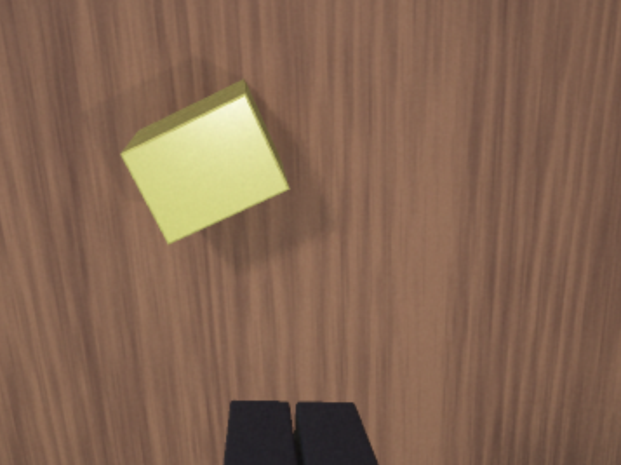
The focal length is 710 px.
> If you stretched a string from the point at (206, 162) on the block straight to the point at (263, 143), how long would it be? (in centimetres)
about 2.7 centimetres
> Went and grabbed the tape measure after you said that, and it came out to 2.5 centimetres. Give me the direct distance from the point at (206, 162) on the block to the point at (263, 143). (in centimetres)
2.5 centimetres
